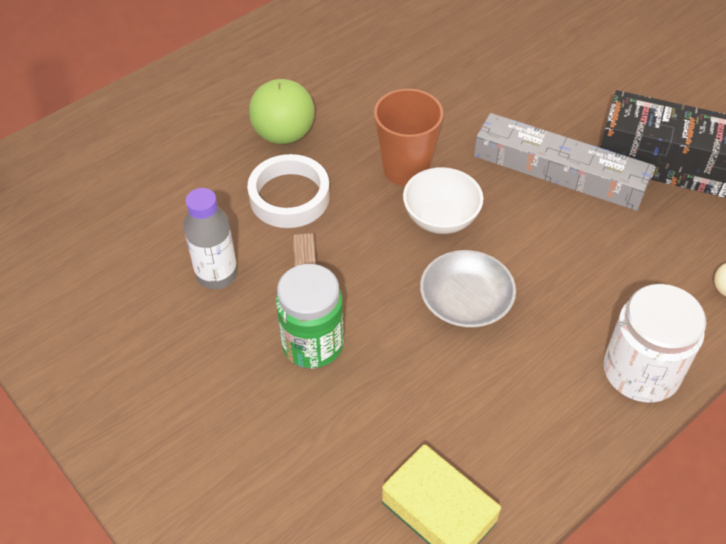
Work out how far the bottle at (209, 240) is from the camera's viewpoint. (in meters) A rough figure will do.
0.97 m
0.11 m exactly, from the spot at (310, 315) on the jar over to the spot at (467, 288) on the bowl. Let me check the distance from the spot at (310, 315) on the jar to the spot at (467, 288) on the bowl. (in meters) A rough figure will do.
0.11 m
